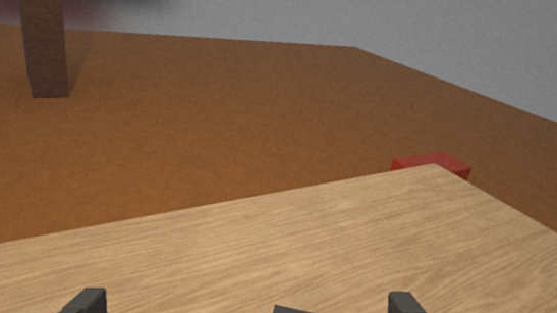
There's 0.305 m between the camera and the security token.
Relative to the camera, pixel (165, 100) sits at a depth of 2.692 m.
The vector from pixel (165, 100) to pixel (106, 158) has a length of 0.925 m.
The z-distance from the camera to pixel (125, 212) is 1.517 m.
